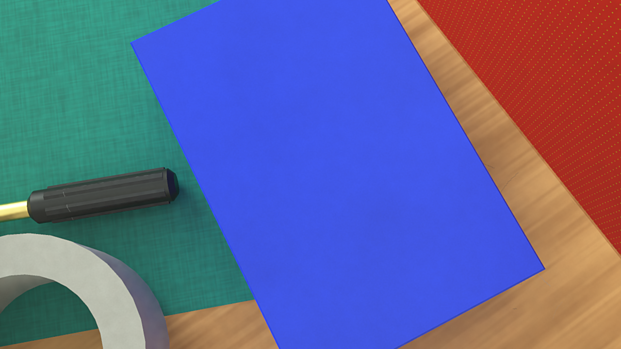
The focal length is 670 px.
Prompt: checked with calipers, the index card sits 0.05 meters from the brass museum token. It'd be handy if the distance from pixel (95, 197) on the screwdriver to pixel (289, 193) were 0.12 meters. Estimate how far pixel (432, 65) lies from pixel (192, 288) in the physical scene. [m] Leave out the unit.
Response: 0.175

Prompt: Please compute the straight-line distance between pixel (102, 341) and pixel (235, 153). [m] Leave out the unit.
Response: 0.099

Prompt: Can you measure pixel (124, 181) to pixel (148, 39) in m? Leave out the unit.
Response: 0.073

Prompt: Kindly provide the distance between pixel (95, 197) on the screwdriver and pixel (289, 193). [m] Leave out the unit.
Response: 0.106

